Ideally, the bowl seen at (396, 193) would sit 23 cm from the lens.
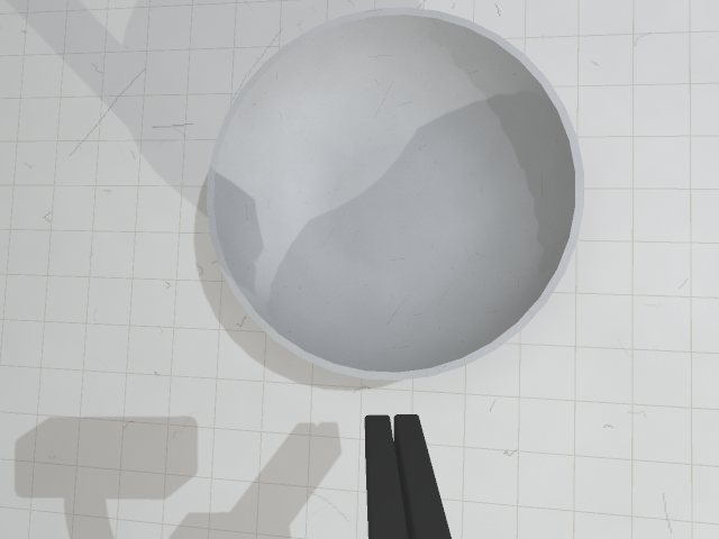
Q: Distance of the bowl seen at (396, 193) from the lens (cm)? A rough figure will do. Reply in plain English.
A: Depth: 21 cm.
